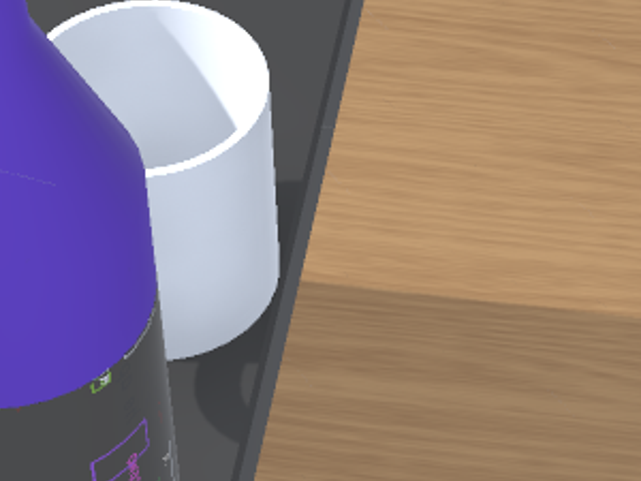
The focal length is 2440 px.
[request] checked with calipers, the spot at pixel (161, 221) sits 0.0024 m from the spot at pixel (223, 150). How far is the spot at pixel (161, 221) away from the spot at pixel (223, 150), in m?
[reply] That 0.0024 m doesn't fit this picture. I'd estimate 0.03 m.
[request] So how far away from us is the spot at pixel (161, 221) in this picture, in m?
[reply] 0.74 m
